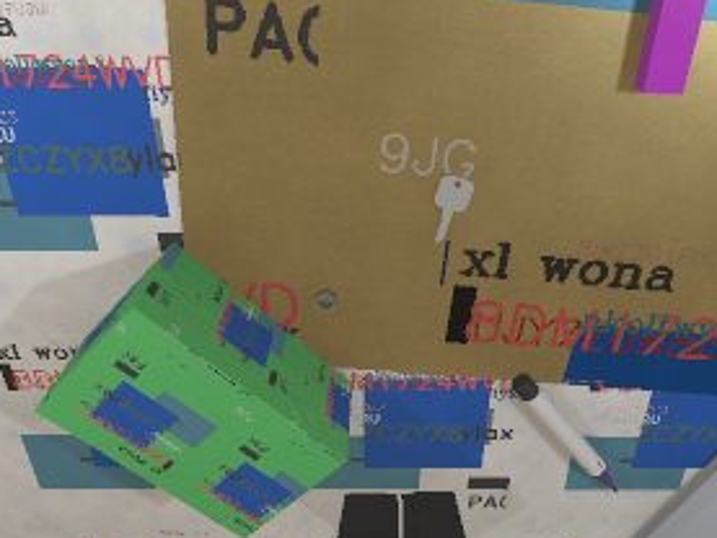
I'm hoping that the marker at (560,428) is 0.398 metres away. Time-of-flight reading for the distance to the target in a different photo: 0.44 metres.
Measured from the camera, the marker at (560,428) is 0.445 metres away.
